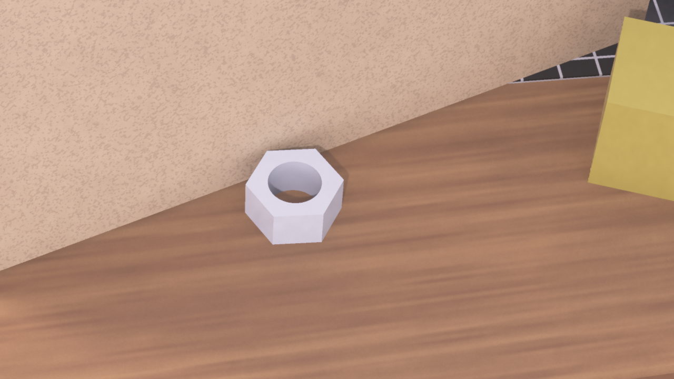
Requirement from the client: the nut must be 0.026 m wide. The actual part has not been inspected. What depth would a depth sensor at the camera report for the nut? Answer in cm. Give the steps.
True span: about 3.6 cm
Edge pixels: (245, 196), (342, 196)
Apparent span = 342 - 245 = 97 px
Focal length: about 1840 px
Depth = focal length * true span / apparent span = 1840 * 3.6 / 97 = 68.3 cm
